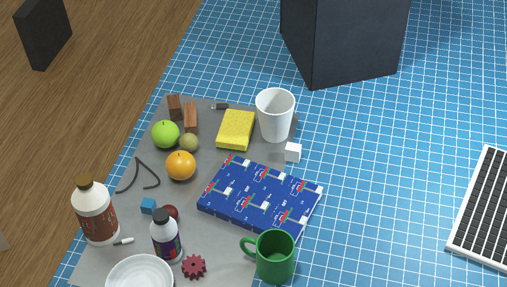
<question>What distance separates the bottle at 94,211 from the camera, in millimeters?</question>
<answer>1102 millimeters.</answer>
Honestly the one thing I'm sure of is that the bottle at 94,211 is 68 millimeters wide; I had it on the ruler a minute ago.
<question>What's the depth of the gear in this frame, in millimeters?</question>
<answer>1123 millimeters.</answer>
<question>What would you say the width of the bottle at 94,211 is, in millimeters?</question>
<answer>68 millimeters.</answer>
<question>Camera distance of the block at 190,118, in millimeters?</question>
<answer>1378 millimeters.</answer>
